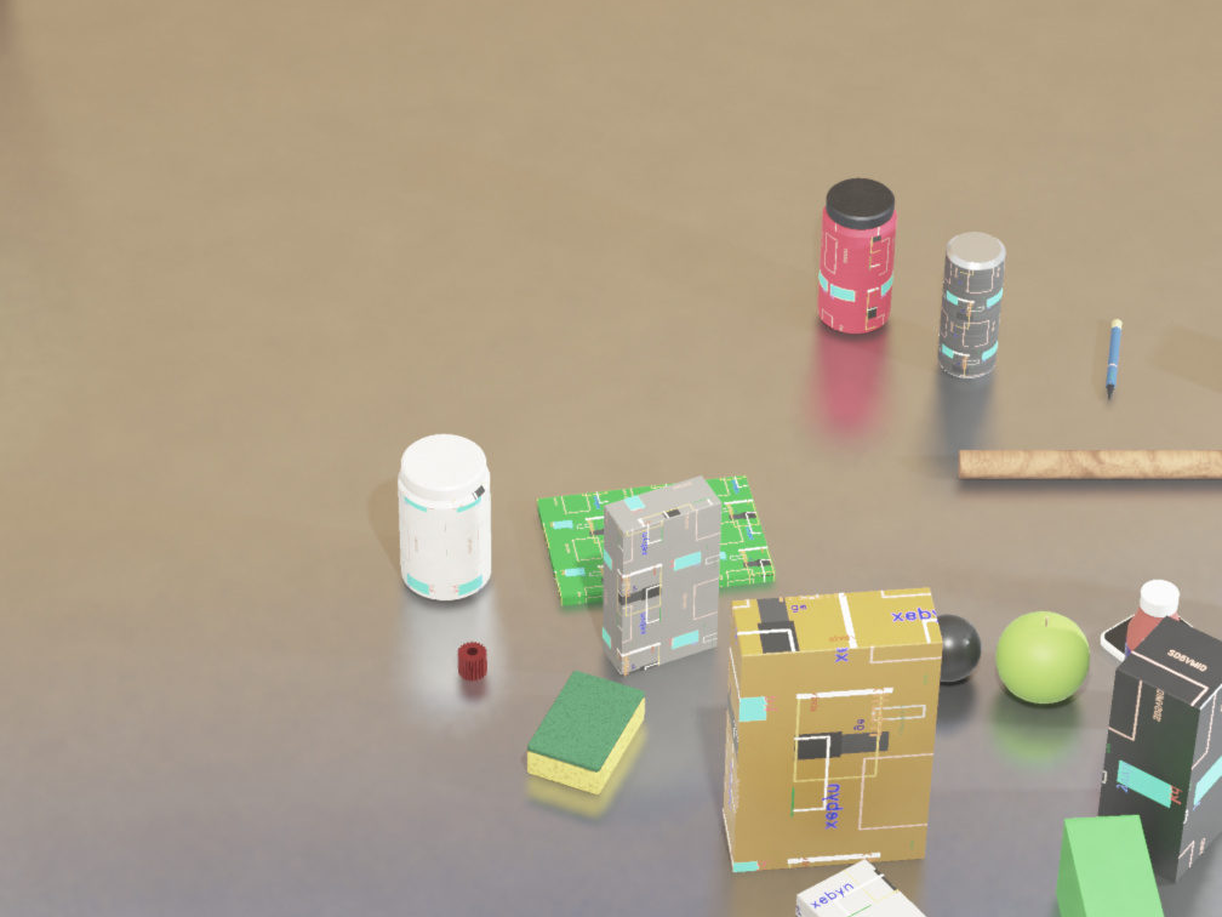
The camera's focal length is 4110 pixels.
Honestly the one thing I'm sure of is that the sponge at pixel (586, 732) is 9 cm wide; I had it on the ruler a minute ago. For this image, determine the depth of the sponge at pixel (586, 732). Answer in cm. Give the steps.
True size ~ 9.0 cm (from the question)
Edges: (549, 710), (622, 753)
Size in pixels = sqrt((622 - 549)**2 + (753 - 710)**2) = 85 px
Distance = focal length * true size / size in pixels = 4110 * 9.0 / 85 = 435.2 cm
